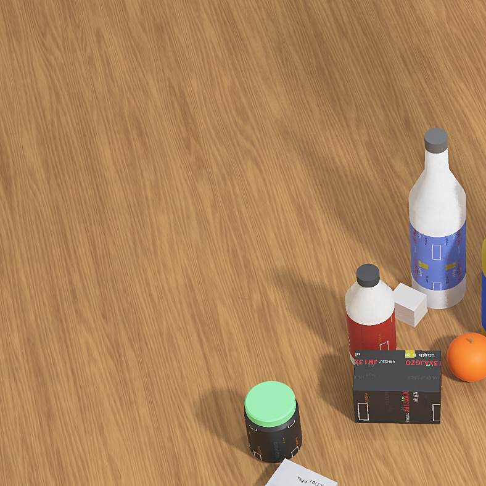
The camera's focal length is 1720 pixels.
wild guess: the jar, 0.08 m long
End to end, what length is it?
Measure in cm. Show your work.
Distance from the camera ~ 220.2 cm
Edge pixels: (266, 381), (279, 462)
Size in pixels = sqrt((279 - 266)**2 + (462 - 381)**2) = 82 px
Real size = distance from the camera * size in pixels / focal length = 220.2 * 82 / 1720 = 10.5 cm
